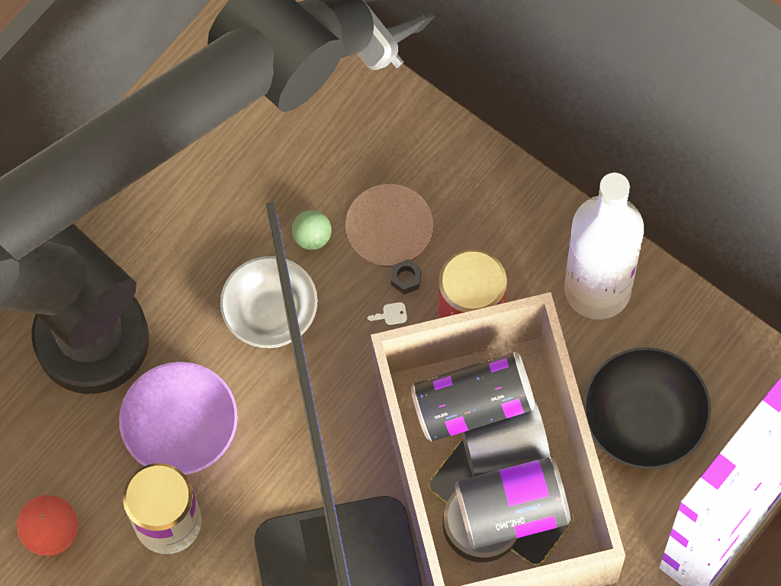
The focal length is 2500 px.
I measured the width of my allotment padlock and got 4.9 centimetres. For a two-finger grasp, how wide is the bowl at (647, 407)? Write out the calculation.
Distance ≈ 274.5 cm
Opposite edges: (588, 424), (707, 391)
Apparent size = √((707 - 588)² + (424 - 391)²) = 123 px
Real size = distance · apparent size / focal length = 274.5 · 123 / 2500 = 13.5 cm
